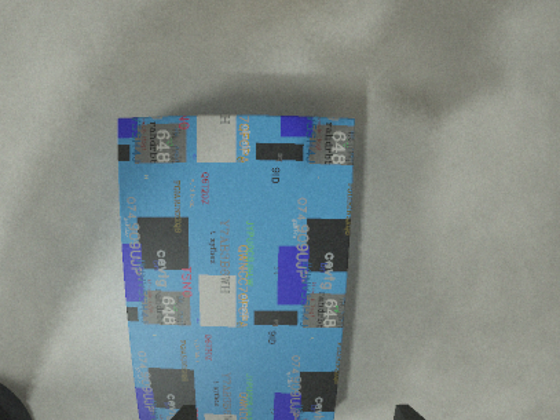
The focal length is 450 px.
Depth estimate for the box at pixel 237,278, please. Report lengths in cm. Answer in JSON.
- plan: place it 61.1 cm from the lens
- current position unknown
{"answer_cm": 24.7}
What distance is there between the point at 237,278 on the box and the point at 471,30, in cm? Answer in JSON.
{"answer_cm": 23.1}
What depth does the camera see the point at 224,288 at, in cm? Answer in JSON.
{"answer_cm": 24.8}
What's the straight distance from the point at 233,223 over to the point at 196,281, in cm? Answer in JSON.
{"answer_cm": 3.9}
